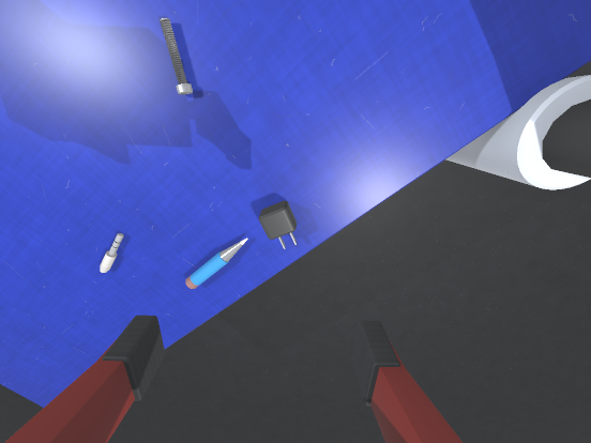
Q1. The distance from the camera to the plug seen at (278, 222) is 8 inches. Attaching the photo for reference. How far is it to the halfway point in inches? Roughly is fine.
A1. 4 inches

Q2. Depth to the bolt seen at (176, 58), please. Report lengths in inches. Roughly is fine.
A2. 7 inches

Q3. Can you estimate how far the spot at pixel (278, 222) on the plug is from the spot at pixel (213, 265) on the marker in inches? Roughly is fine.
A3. 3 inches

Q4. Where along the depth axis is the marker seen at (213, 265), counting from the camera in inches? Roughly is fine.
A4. 9 inches

